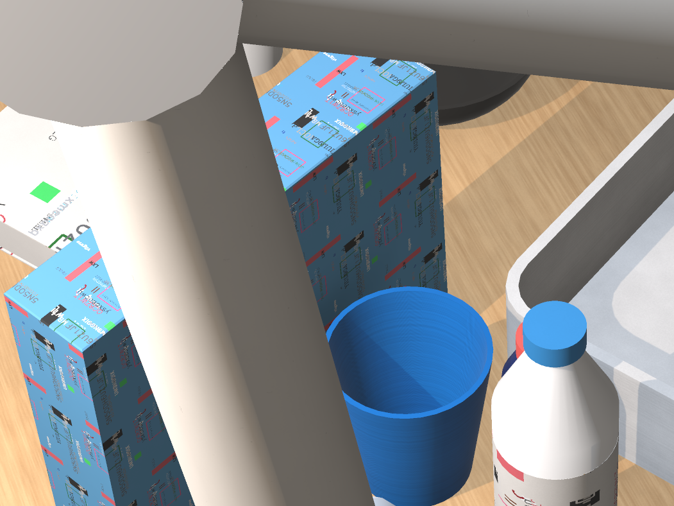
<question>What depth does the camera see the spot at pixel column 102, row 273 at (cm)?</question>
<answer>125.2 cm</answer>
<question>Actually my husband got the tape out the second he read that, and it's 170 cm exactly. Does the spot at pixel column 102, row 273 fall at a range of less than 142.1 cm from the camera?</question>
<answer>nope</answer>
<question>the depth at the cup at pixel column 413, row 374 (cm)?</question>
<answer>189.7 cm</answer>
